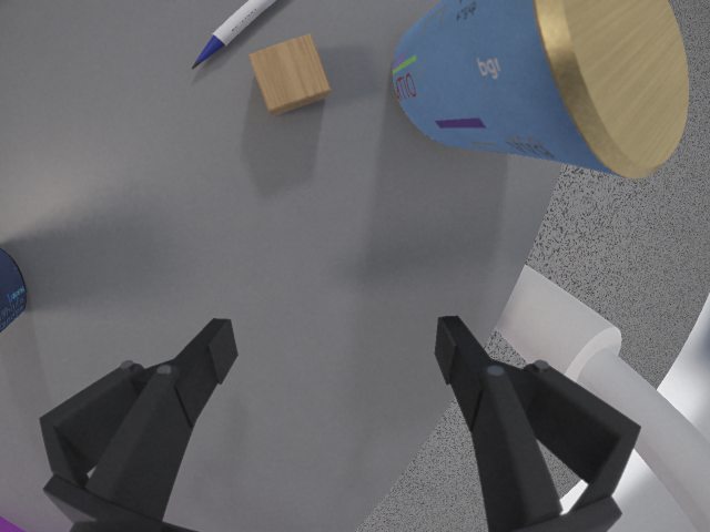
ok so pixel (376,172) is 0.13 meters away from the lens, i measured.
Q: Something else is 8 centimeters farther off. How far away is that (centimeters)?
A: 21 centimeters
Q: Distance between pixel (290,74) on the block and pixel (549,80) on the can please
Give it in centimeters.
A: Roughly 8 centimeters
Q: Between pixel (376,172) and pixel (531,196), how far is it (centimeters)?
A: Roughly 8.6 centimeters
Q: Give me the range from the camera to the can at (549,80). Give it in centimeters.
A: Roughly 4.2 centimeters
